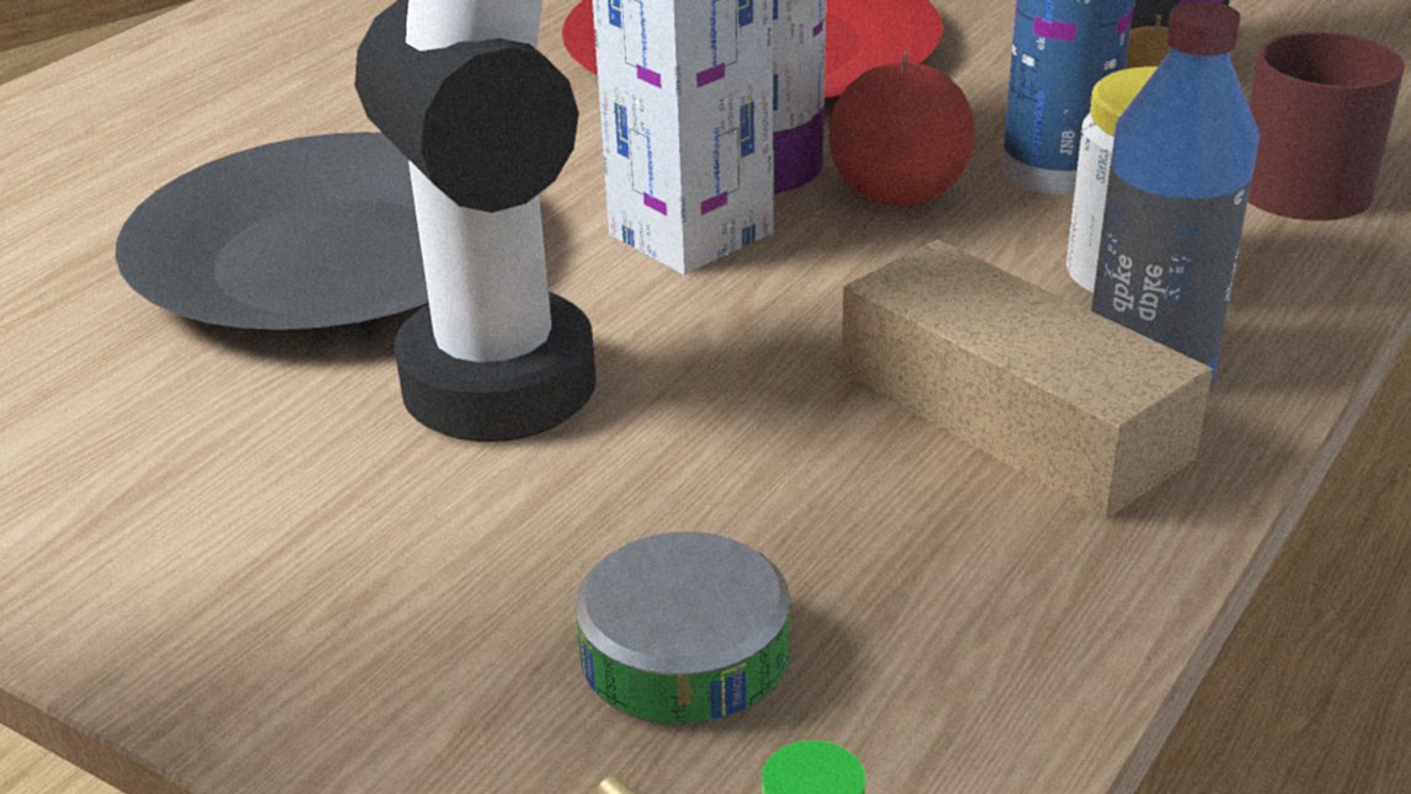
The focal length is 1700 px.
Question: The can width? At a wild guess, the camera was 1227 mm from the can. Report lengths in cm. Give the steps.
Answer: Distance from the camera ≈ 65.8 cm
Endpoints: (577, 628), (789, 628)
Size in pixels = 789 − 577 = 212 px
True size = distance from the camera × size in pixels ÷ focal length = 65.8 × 212 ÷ 1700 = 8.2 cm
